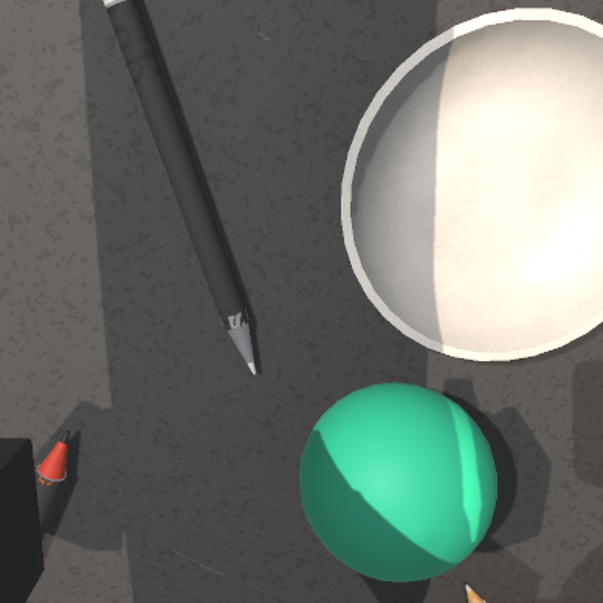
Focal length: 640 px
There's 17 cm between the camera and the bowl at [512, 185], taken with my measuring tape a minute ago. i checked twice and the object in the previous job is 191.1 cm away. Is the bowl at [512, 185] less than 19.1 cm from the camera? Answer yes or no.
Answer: yes
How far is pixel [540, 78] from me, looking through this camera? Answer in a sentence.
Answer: The range from the camera to pixel [540, 78] is 16 cm.
